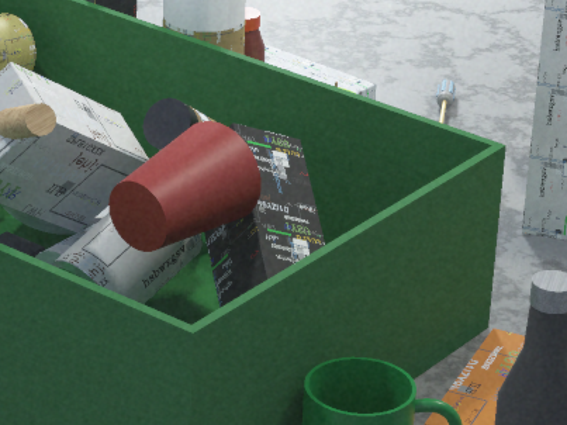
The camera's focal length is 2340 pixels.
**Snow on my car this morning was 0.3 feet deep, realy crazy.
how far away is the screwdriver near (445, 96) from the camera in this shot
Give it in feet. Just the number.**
7.7

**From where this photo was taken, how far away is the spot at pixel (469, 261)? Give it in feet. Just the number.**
6.2

